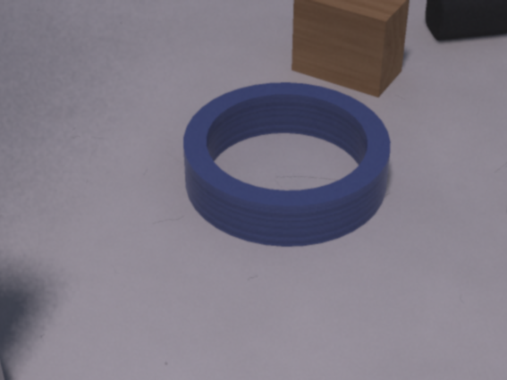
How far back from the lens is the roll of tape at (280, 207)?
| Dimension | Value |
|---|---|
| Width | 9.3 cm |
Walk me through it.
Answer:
Actual size ≈ 9.3 cm (as stated)
Edge pixels: (184, 164), (388, 164)
Size in the image = 388 - 184 = 204 px
Focal length ≈ 1020 px
Distance from the camera = focal length * actual size / size in the image = 1020 * 9.3 / 204 = 46.5 cm
